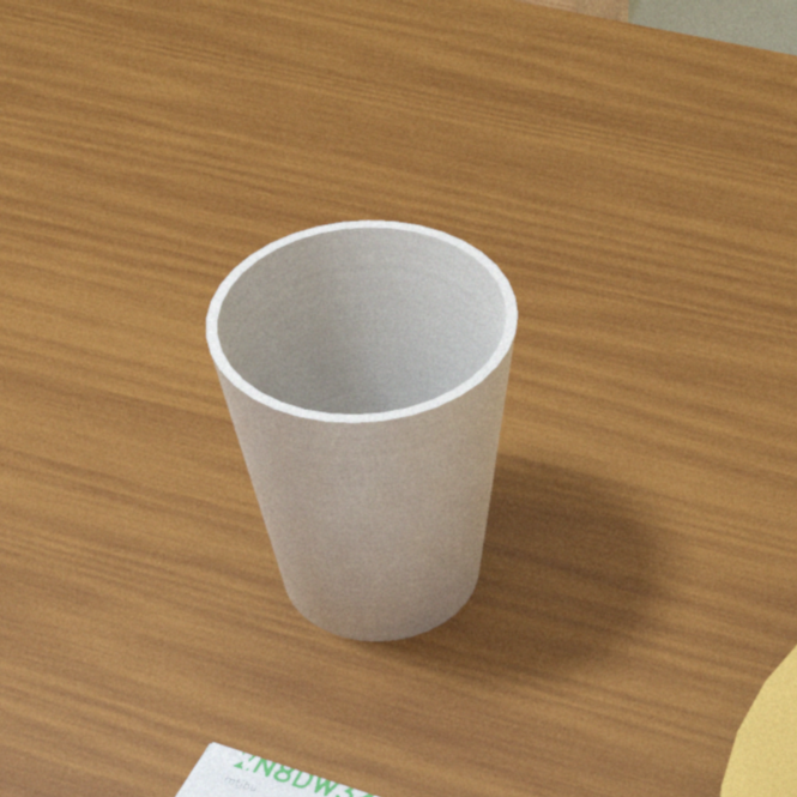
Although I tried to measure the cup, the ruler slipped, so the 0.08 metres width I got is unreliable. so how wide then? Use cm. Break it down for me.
Distance ≈ 64.0 cm
Opposite edges: (247, 468), (506, 386)
Size in the image = √((506 - 247)² + (468 - 386)²) = 272 px
Focal length ≈ 2250 px
True size = distance · size in the image / focal length = 64.0 · 272 / 2250 = 7.7 cm
